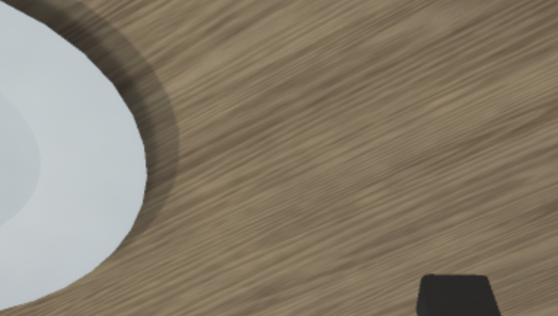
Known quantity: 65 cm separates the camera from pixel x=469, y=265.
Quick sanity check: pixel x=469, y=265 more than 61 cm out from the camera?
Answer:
yes
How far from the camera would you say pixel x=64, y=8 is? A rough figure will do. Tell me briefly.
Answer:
Depth: 44 cm.
